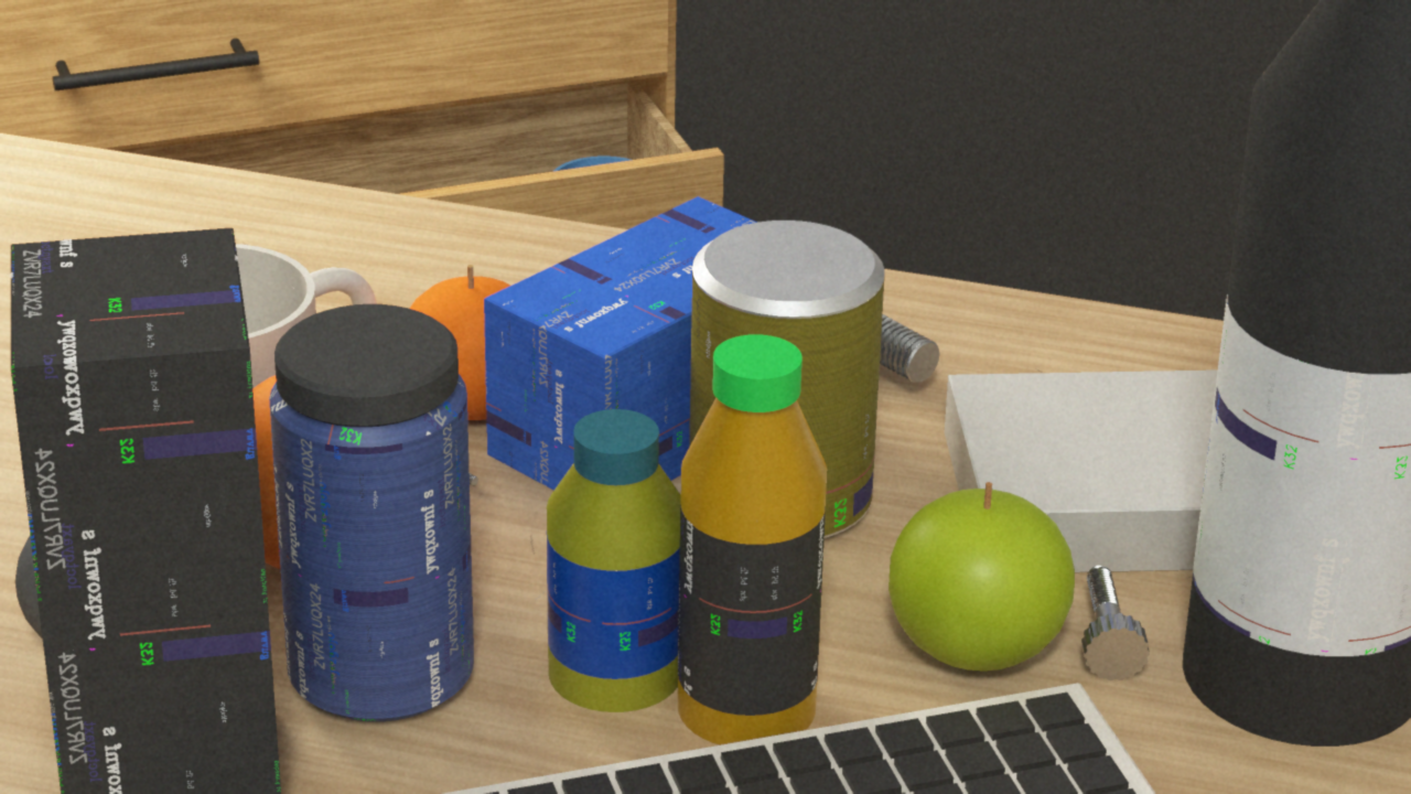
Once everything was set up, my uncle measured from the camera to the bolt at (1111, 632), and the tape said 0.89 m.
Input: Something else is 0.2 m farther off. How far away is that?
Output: 1.09 m
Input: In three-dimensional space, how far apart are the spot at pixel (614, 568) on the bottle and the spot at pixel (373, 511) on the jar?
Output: 0.073 m
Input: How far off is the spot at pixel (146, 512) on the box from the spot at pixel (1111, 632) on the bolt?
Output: 0.297 m
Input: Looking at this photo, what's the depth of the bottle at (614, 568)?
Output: 0.855 m
